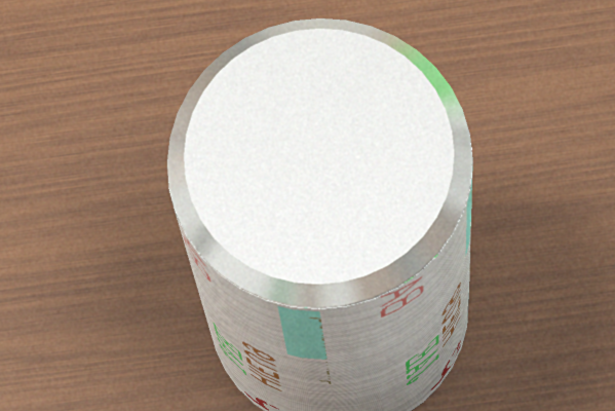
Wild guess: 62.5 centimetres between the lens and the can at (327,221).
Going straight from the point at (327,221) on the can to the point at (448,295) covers 5.3 centimetres.
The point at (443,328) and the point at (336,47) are 8.4 centimetres apart.
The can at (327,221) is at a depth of 60 centimetres.
